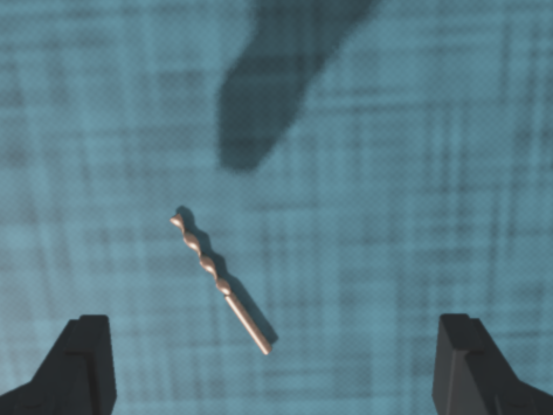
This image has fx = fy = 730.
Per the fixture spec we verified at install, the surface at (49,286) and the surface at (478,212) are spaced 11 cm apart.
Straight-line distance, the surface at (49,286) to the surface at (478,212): 11 cm.
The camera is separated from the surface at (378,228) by 18.2 cm.
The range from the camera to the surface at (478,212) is 18 cm.
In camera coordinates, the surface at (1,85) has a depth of 16.7 cm.
